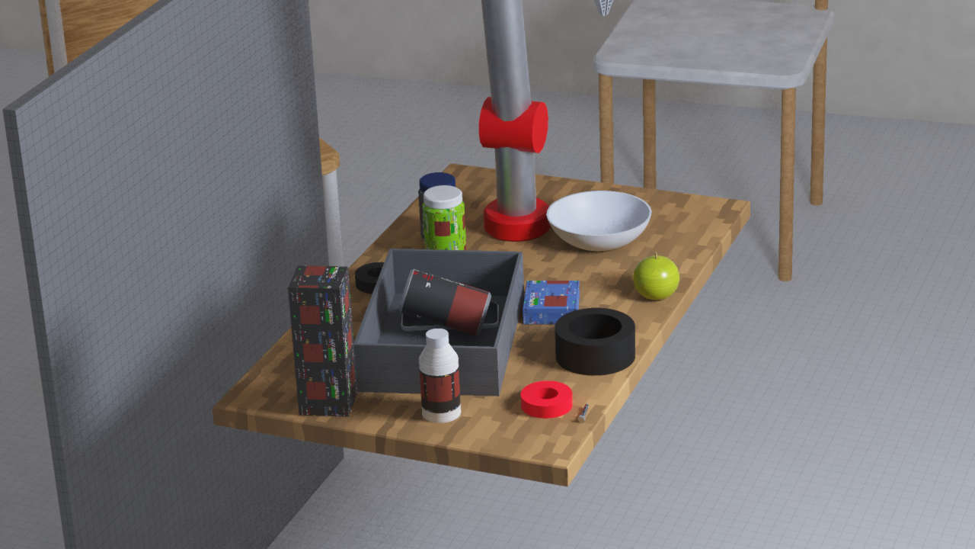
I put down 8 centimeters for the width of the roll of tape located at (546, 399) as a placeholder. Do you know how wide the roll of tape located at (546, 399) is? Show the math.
Depth ≈ 320.6 cm
Endpoints: (521, 399), (572, 399)
Span in the image = 572 − 521 = 51 px
Focal length ≈ 2360 px
True span = depth × span in the image ÷ focal length = 320.6 × 51 ÷ 2360 = 6.9 cm
